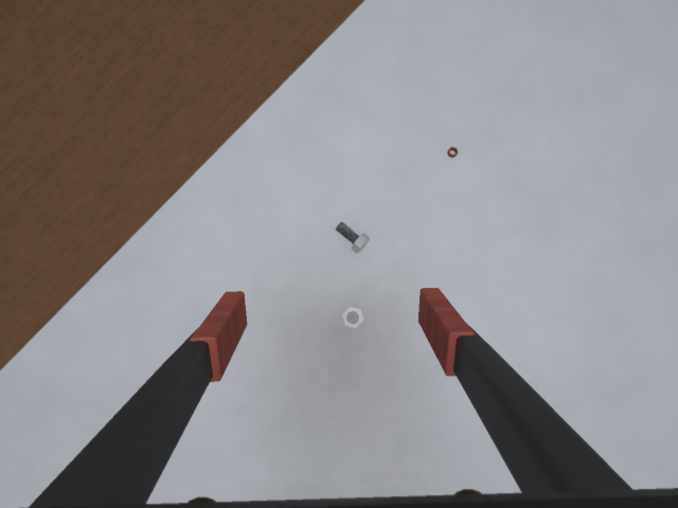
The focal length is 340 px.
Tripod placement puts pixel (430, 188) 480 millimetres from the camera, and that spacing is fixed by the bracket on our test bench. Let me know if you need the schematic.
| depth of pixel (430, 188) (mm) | 480 |
